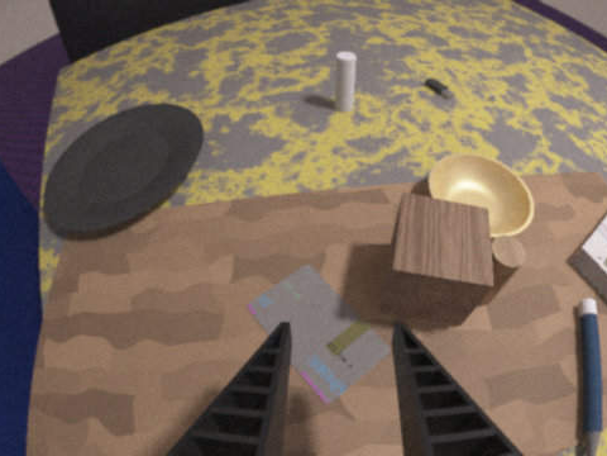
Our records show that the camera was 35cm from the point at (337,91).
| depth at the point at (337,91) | 35cm |
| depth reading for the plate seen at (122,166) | 33cm |
